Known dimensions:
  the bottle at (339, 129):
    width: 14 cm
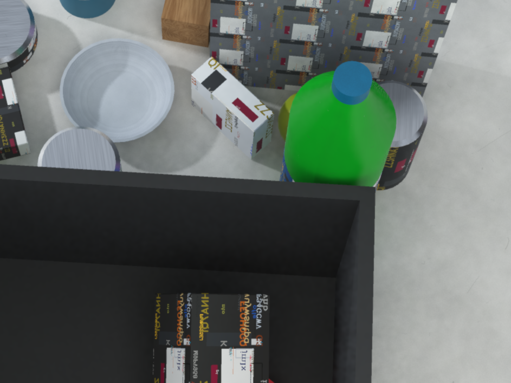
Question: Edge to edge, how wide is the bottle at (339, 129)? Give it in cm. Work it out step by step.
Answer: Real span = 14.0 cm (your figure)
No estimate is needed, so the answer is 14.0 cm.
